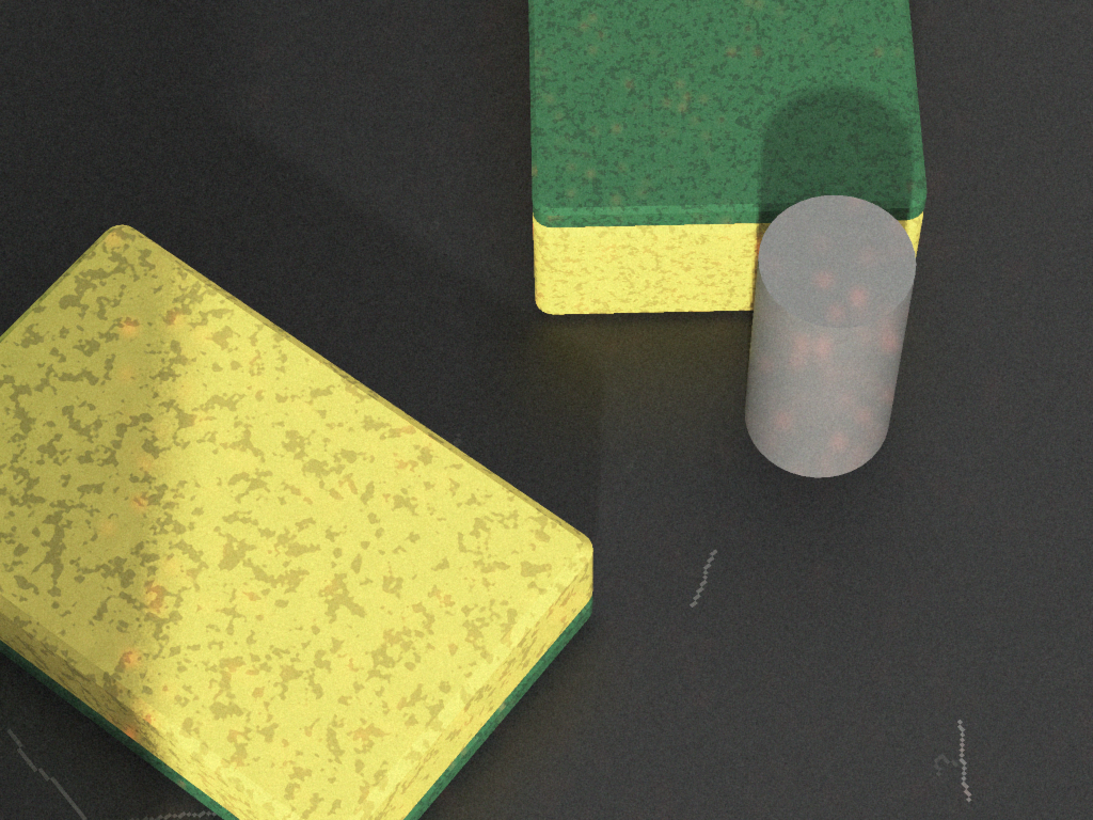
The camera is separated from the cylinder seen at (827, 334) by 52.4 cm.
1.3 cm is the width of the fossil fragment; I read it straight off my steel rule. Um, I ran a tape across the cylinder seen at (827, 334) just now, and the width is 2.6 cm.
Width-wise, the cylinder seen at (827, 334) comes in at 2.6 cm.
